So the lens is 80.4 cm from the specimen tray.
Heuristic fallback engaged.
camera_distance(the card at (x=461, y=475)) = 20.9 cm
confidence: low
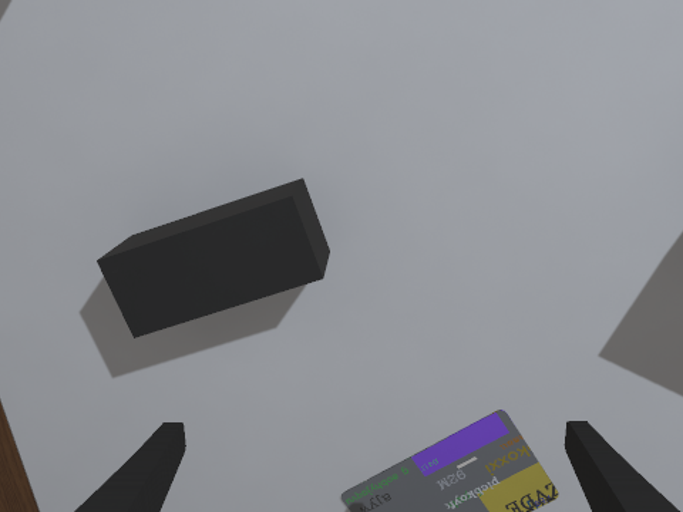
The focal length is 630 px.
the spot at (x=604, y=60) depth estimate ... 22.9 cm
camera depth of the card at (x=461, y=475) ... 28.4 cm
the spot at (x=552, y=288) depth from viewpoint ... 25.6 cm
